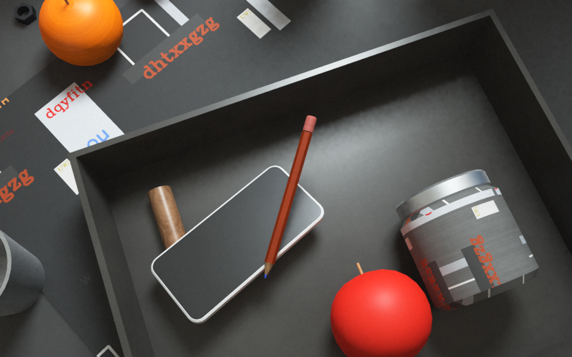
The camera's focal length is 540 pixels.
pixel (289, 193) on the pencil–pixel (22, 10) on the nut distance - 365 mm
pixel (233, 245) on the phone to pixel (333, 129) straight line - 157 mm
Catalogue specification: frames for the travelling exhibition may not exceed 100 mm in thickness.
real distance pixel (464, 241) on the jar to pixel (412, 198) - 55 mm
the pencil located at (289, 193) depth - 457 mm
